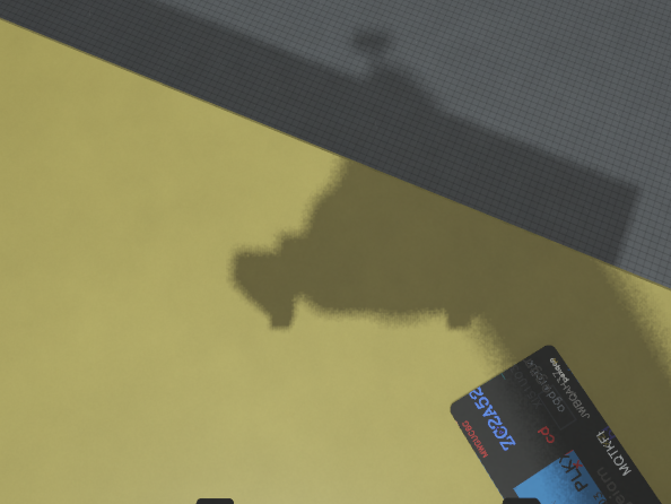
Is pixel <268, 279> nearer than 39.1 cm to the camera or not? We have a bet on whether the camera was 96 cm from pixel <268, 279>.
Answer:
yes
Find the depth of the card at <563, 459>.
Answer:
About 22.6 cm from the camera.
